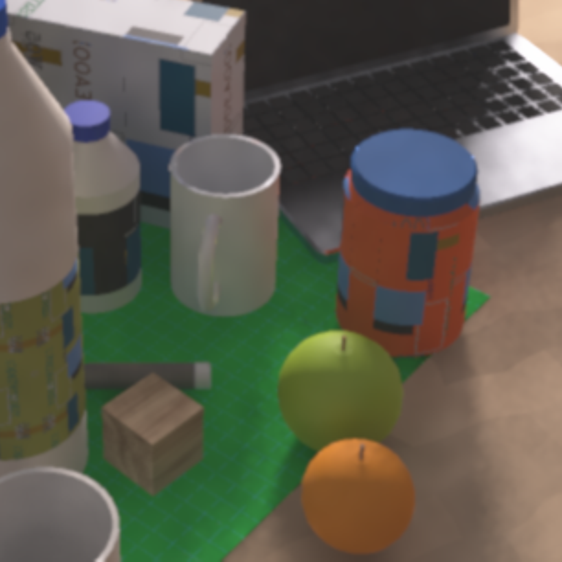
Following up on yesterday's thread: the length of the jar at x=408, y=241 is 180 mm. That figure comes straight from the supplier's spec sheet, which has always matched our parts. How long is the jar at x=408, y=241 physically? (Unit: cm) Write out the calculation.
Real span = 18.0 cm, as given
No estimate is needed, so the answer is 18.0 cm.
